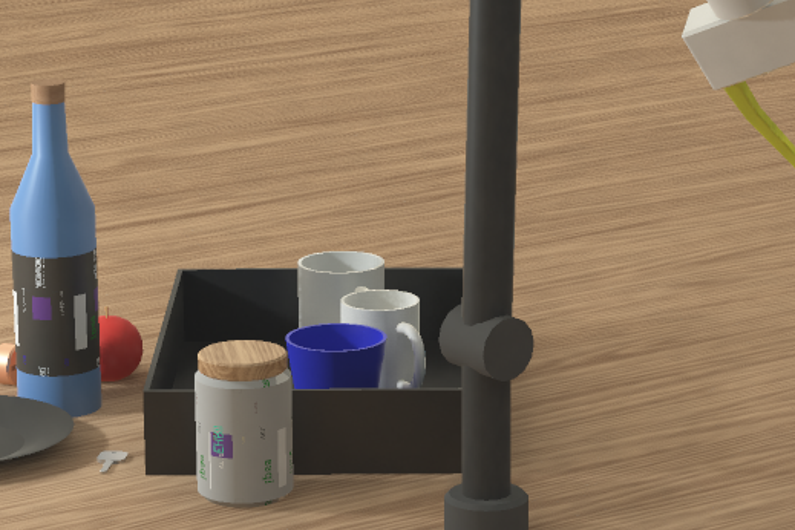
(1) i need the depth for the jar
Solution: 2.57 m
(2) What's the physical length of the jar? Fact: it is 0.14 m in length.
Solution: 0.14 m
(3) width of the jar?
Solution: 0.08 m
